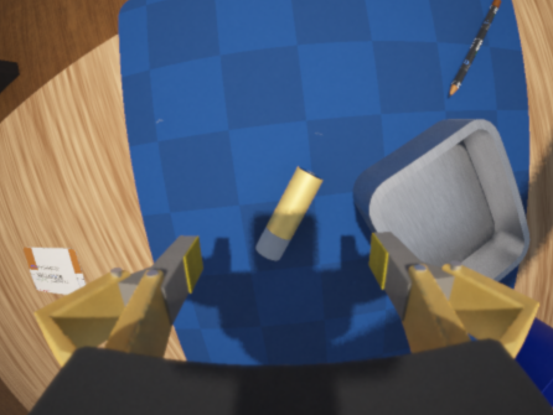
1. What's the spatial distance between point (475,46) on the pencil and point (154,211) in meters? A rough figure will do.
Straight line: 0.31 meters.
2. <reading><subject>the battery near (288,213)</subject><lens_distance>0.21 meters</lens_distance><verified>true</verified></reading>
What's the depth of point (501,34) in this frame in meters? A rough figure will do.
The camera is 0.18 meters from point (501,34).
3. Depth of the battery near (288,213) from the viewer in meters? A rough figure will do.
It's 0.21 meters away.
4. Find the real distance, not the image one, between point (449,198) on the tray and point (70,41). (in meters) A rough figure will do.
It comes to 1.39 meters.
